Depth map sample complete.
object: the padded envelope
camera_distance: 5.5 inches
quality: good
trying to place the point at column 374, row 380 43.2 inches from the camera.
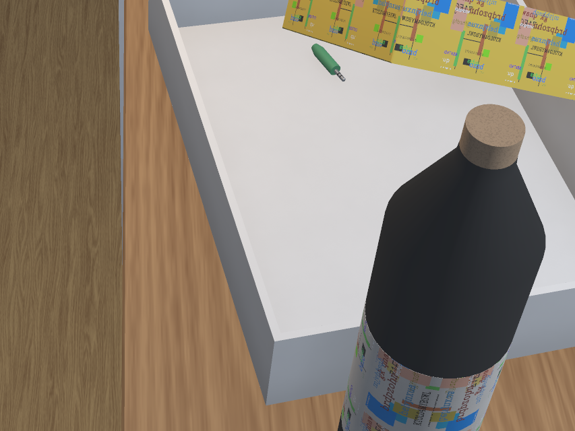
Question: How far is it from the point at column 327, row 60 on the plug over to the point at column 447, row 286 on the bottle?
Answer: 18.7 inches.

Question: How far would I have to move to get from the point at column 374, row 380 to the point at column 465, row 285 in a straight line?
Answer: 4.6 inches.

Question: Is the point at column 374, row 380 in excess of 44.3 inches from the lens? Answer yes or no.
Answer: No.

